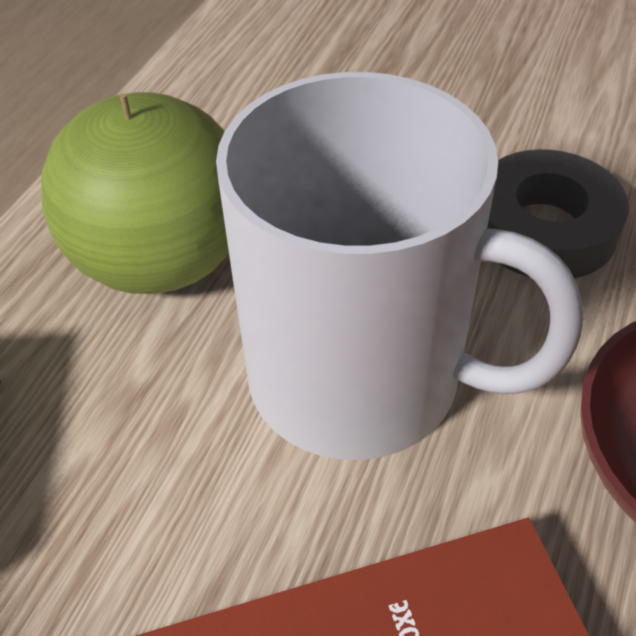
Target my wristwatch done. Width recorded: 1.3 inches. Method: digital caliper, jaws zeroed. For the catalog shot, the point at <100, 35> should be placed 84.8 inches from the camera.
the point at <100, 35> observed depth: 71.3 inches
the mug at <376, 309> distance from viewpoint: 9.6 inches
